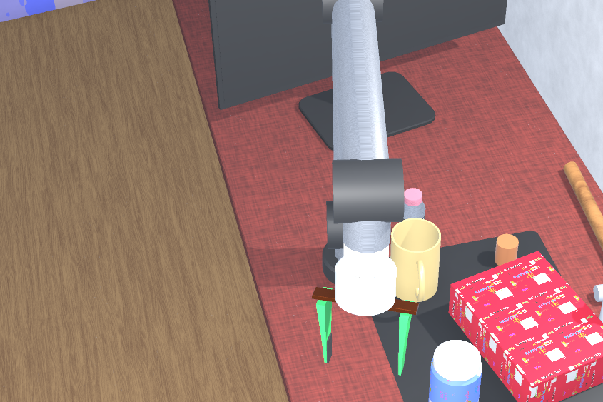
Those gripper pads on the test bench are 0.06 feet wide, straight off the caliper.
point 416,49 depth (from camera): 7.3 feet
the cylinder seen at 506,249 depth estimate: 6.3 feet
